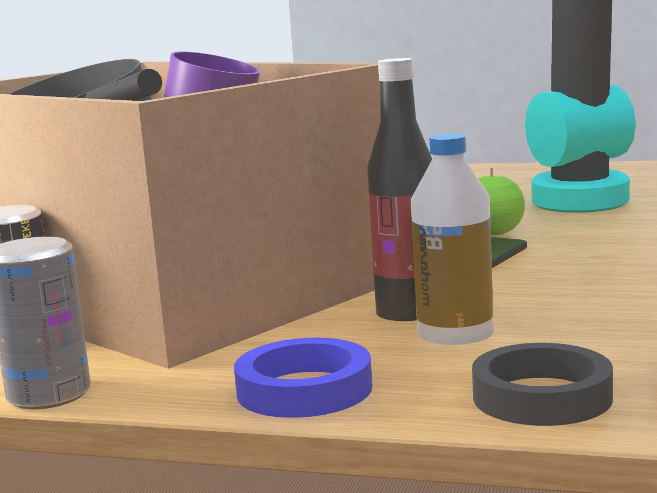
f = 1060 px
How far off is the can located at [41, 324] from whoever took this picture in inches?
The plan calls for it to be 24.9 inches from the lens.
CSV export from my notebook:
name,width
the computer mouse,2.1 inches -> 31.1
